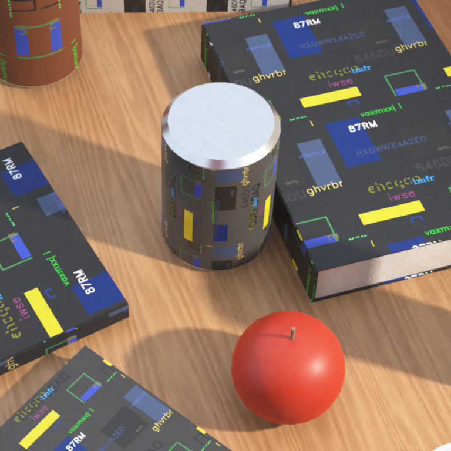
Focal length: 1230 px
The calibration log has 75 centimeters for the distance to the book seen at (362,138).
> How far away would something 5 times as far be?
375 centimeters.
